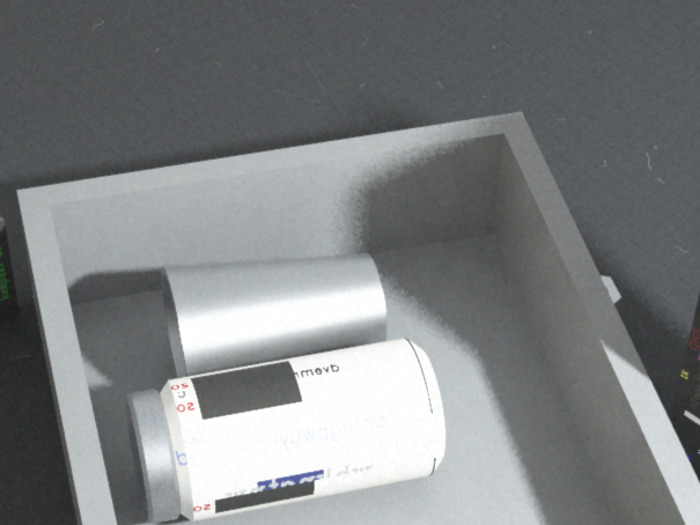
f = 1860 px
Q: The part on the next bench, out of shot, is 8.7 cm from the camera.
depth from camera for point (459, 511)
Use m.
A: 0.873
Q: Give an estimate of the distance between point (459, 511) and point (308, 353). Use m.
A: 0.105
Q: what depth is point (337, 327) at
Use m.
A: 0.893
